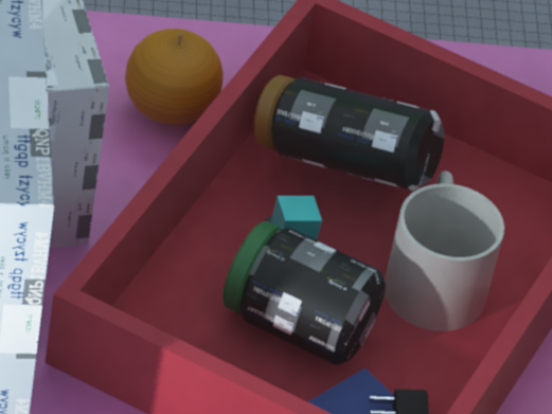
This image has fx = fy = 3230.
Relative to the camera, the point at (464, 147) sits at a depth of 8.4 feet.
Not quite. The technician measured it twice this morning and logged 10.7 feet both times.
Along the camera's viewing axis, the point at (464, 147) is 10.7 feet out.
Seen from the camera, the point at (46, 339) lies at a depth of 9.9 feet.
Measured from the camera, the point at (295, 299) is 9.8 feet away.
